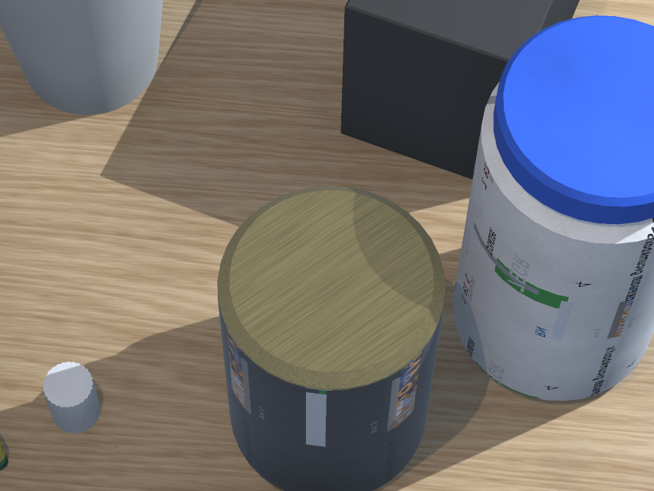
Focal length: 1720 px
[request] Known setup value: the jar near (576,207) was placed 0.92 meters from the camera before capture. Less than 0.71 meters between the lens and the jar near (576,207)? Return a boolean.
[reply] false
